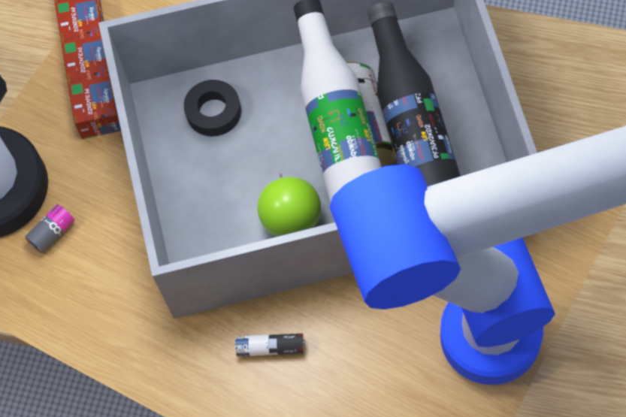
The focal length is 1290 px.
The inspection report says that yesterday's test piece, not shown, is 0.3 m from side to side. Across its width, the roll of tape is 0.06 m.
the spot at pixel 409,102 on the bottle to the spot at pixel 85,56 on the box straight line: 0.38 m
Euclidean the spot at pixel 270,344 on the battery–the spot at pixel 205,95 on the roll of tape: 0.31 m
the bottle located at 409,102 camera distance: 1.35 m
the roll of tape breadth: 0.06 m
